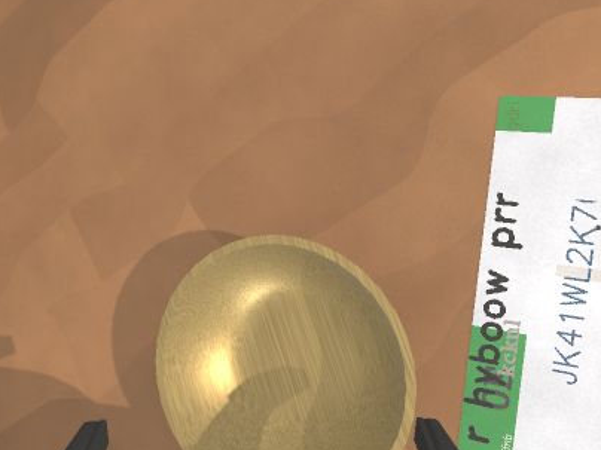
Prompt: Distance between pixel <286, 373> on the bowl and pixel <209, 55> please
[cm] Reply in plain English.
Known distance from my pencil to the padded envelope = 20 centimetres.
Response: Just about 12.9 centimetres.

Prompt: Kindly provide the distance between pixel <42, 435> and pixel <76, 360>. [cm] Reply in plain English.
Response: They're about 4.2 centimetres apart.

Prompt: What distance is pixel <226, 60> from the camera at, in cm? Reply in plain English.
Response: 21.6 centimetres.

